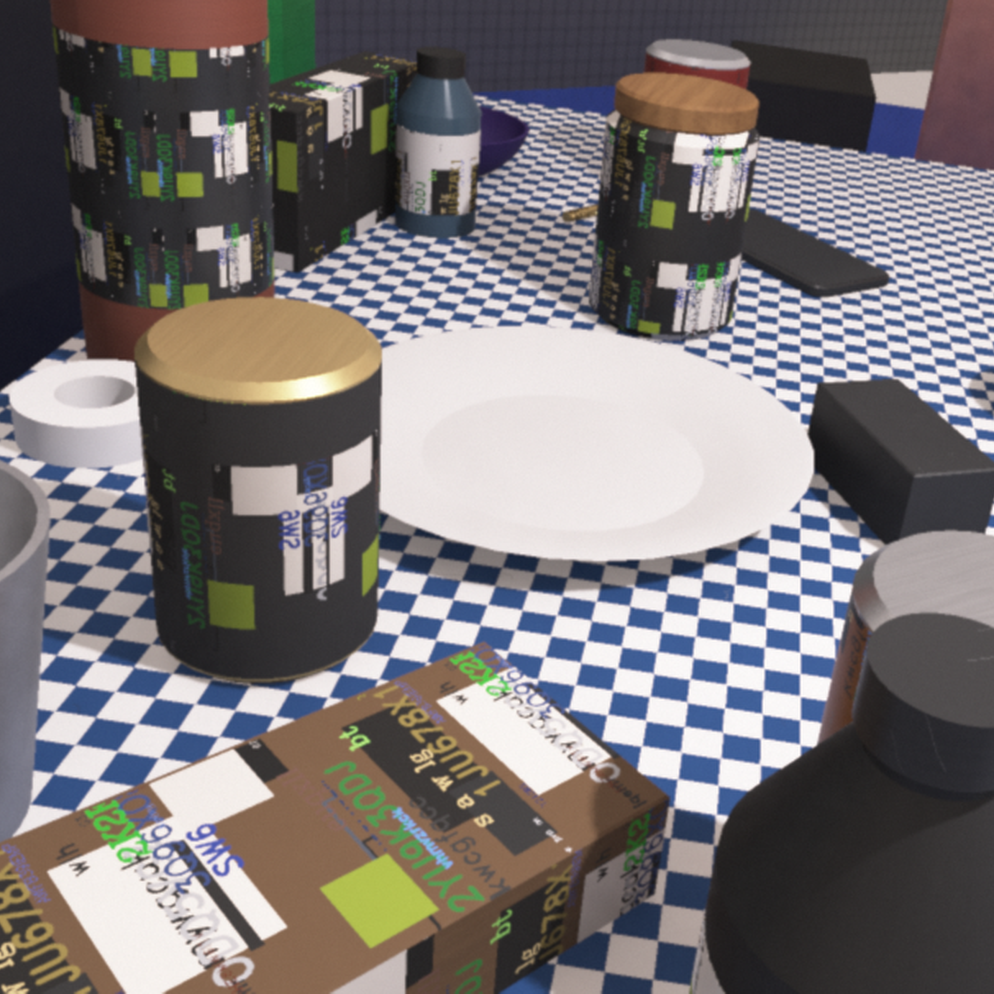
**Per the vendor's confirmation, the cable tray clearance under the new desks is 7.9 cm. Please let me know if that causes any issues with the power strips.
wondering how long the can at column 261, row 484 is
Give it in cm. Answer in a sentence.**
The span of the can at column 261, row 484 along its longest direction is 12.6 cm.

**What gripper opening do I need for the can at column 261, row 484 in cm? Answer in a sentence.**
The span of the can at column 261, row 484 from edge to edge is 7.1 cm.

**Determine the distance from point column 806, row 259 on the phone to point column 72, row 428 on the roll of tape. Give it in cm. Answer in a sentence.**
A string stretched from point column 806, row 259 on the phone to point column 72, row 428 on the roll of tape would measure 48.4 cm.

